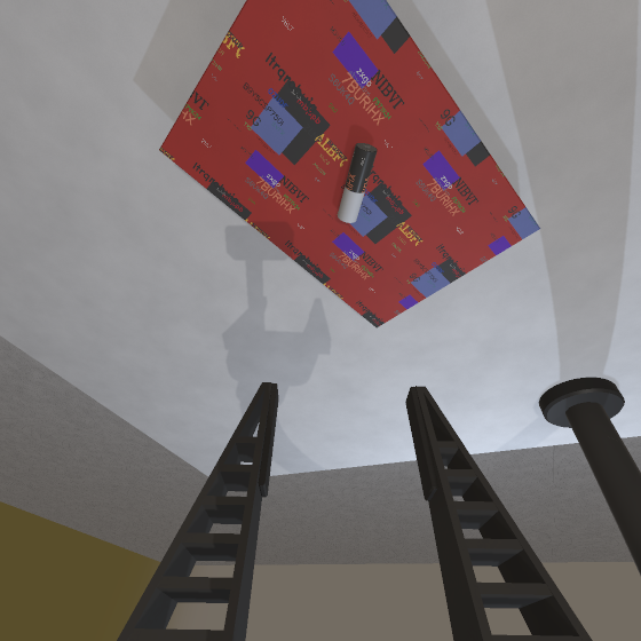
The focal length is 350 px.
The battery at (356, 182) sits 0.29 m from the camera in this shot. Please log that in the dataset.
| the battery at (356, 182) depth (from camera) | 0.29 m |
